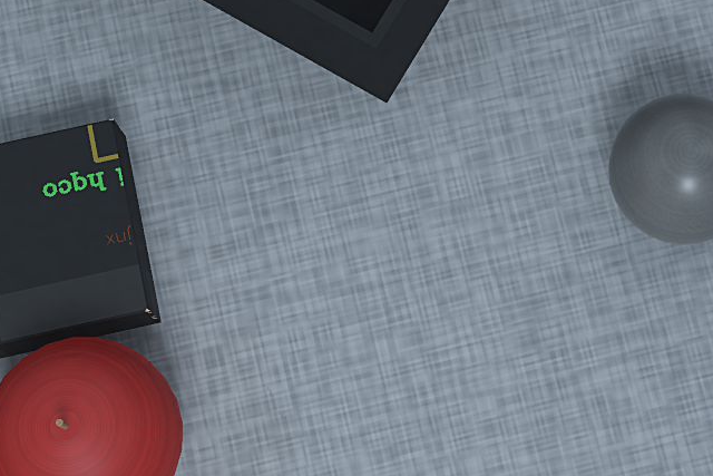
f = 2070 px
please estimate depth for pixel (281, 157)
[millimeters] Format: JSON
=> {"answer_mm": 809}
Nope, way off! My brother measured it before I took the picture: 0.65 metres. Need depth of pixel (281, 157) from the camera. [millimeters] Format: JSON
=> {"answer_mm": 650}
